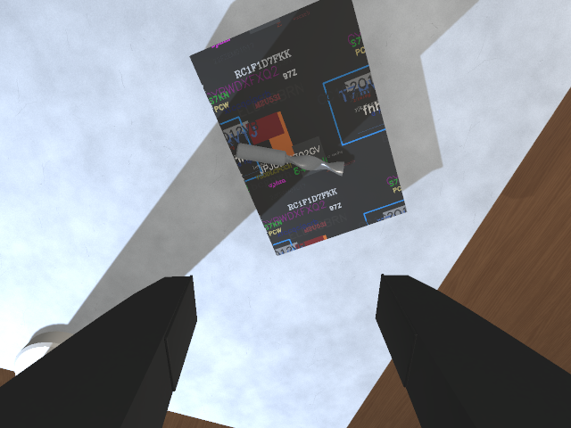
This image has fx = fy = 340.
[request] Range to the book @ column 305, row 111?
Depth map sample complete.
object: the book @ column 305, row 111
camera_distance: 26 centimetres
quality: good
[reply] 26 centimetres.
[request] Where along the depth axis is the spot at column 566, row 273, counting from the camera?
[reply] Around 113.8 centimetres.
